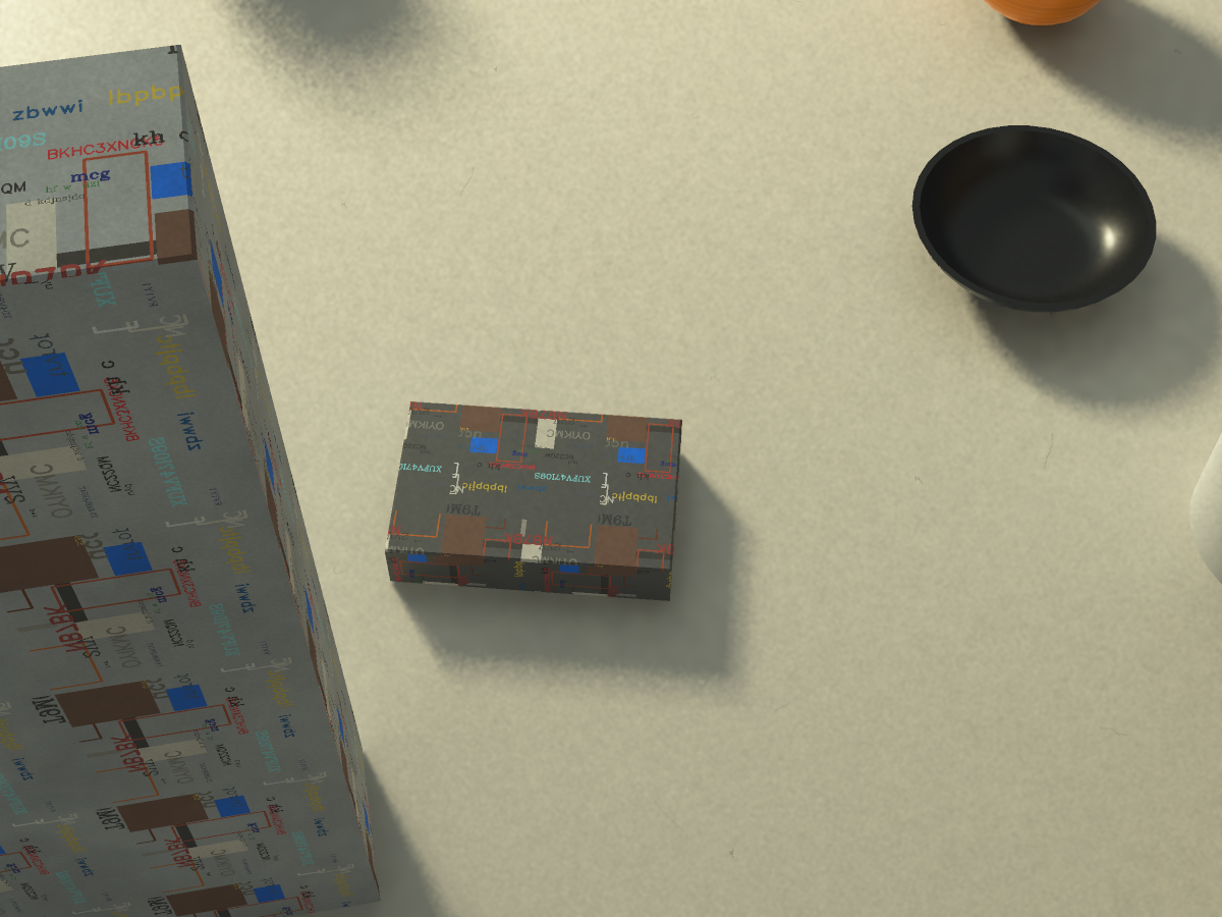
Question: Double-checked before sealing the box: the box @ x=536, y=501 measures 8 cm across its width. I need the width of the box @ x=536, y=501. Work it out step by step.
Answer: Actual span = 8.0 cm, as given
Answer: 8.0 cm
